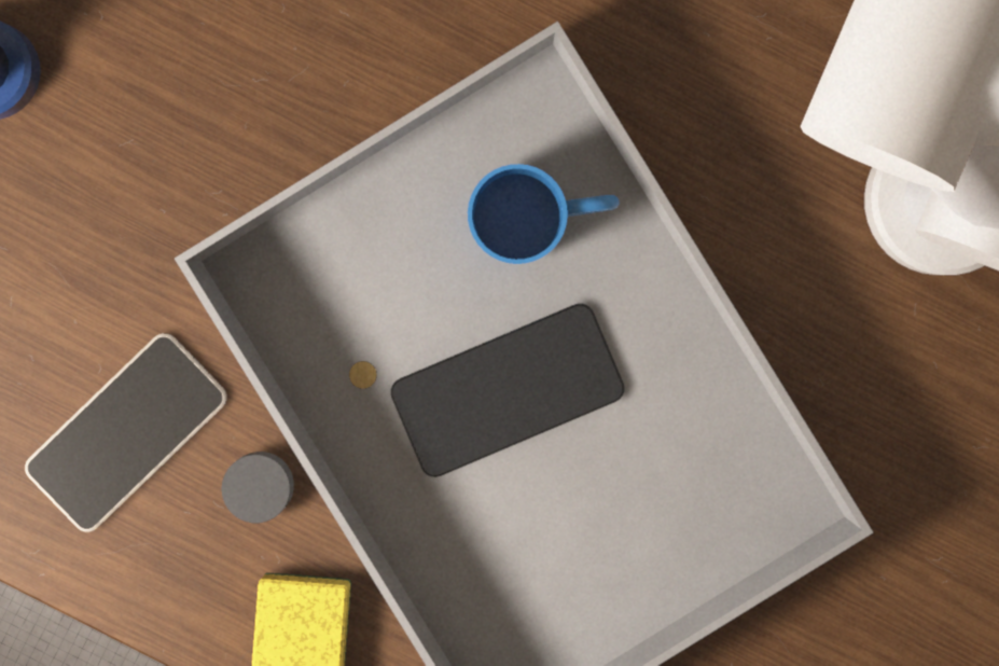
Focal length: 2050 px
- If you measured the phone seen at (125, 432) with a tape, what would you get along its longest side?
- Around 0.14 m
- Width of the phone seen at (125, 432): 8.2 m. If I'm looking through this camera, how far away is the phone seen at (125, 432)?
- Around 1.43 m
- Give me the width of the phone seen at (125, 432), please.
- About 0.07 m, going by the photo. Is 8.2 m a typo?
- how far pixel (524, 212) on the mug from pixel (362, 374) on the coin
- Around 0.16 m
